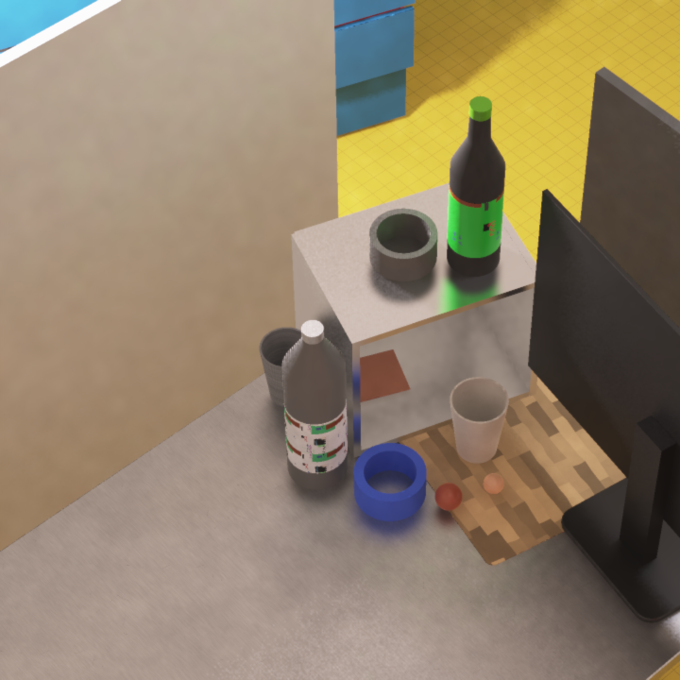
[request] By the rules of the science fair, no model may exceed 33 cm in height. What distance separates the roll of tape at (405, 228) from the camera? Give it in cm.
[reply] 310 cm.
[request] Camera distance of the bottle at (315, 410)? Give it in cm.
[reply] 301 cm.
